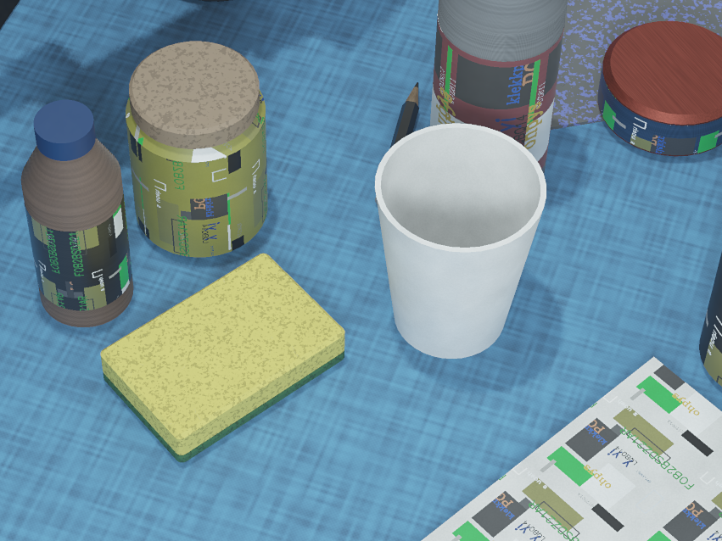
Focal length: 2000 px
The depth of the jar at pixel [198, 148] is 1044 mm.
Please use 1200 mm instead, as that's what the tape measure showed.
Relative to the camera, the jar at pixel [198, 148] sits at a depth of 1200 mm.
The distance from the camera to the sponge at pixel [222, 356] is 1199 mm.
